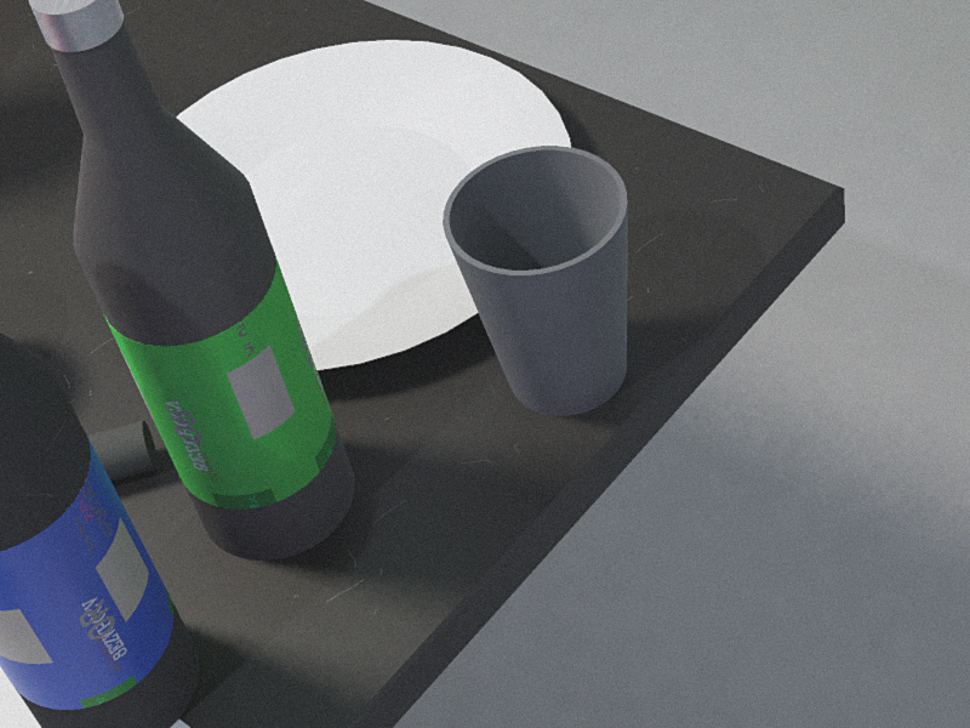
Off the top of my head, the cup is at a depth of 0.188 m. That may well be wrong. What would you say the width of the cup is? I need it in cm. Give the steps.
Distance from the camera ≈ 82.7 cm
Edge pixels: (464, 280), (626, 280)
Apparent size = 626 - 464 = 162 px
Focal length ≈ 1830 px
Actual size = distance from the camera × apparent size / focal length = 82.7 × 162 / 1830 = 7.3 cm
